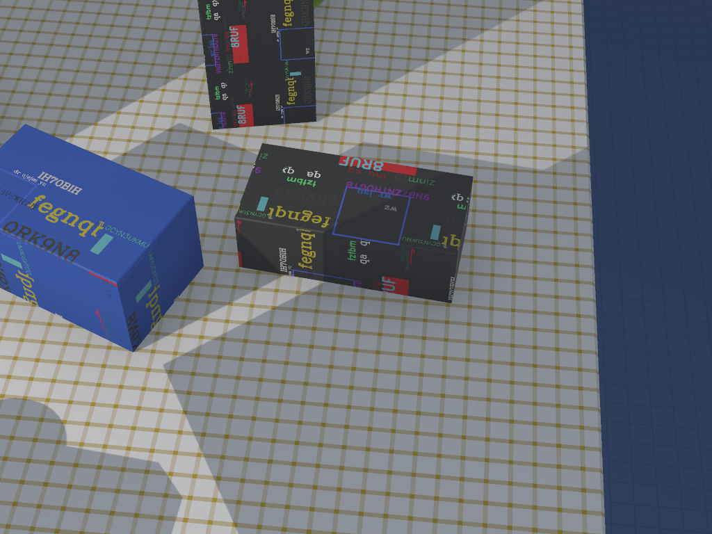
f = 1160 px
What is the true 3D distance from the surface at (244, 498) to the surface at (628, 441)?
89.7 centimeters.
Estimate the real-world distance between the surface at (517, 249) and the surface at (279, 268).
15.2 centimeters.
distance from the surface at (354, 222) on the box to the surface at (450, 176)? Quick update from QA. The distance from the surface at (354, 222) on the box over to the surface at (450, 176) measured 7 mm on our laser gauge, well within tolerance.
7 mm can't be right. It looks like about 7 centimeters.
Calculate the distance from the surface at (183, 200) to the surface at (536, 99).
28.7 centimeters.
